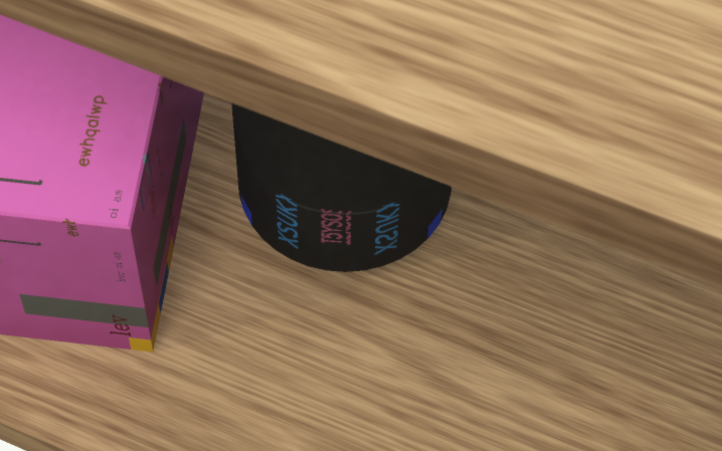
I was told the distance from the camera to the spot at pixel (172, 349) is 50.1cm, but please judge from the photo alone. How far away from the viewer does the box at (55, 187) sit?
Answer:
50.1cm
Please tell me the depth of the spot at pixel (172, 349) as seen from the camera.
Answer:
56.1cm
